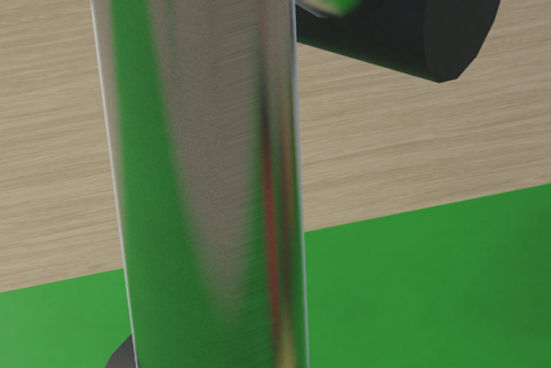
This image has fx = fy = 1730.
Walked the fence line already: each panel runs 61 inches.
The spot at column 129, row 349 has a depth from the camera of 33 inches.
